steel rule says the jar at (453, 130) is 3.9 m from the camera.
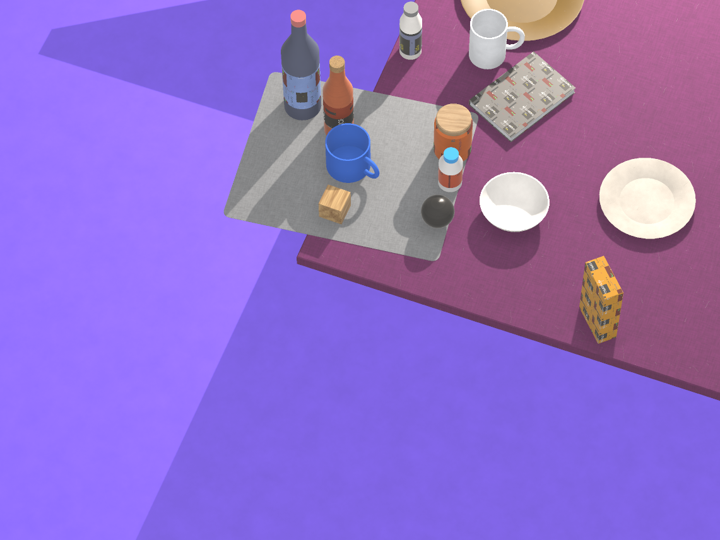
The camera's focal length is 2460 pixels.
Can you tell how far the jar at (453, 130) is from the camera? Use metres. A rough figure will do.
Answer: 3.9 m
